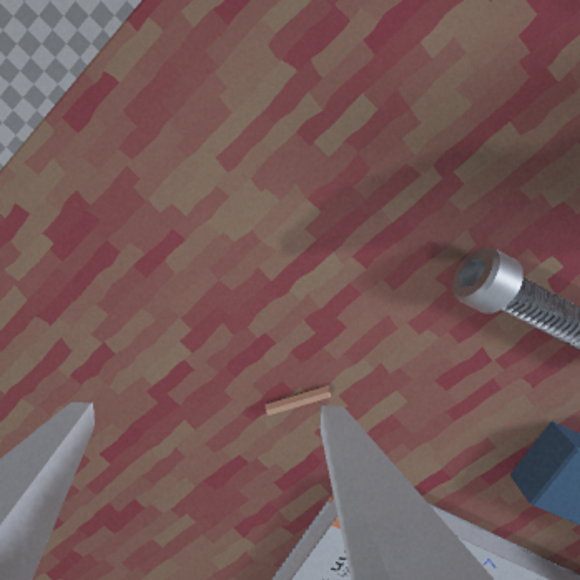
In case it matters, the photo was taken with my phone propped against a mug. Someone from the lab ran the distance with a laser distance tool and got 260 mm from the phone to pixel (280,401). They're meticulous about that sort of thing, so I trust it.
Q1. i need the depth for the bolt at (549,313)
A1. 224 mm

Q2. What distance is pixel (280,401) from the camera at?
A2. 260 mm

